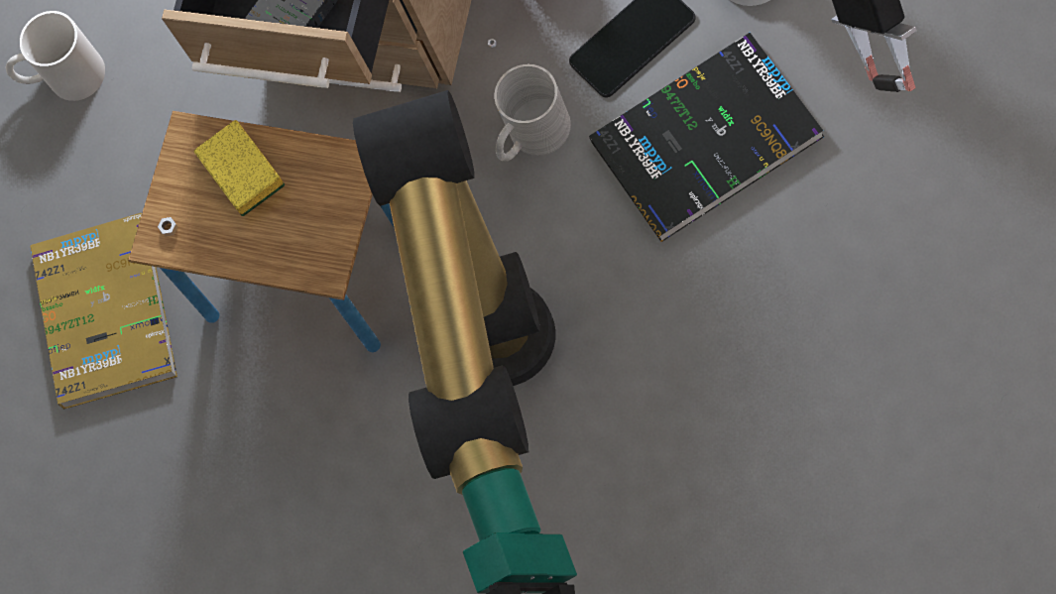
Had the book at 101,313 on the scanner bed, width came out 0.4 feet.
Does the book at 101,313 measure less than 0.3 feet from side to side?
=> no
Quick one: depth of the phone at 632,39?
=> 8.6 feet
